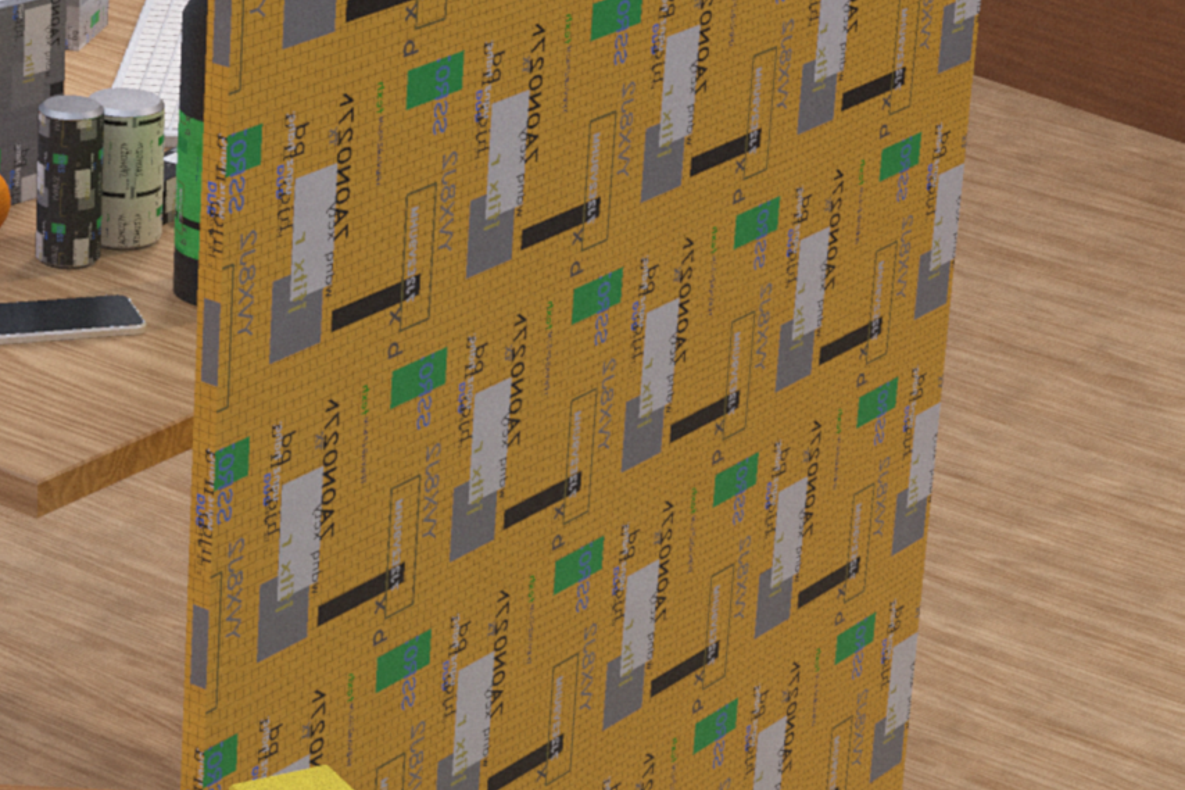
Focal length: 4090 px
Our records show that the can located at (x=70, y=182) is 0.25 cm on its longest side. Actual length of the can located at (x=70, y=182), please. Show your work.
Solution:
0.25 cm can't be right, so I'll go by the picture.
Depth ≈ 329.9 cm
Edge pixels: (67, 268), (71, 96)
Apparent span = √((71 - 67)² + (268 - 96)²) = 172 px
Real span = depth · apparent span / focal length = 329.9 · 172 / 4090 = 13.9 cm
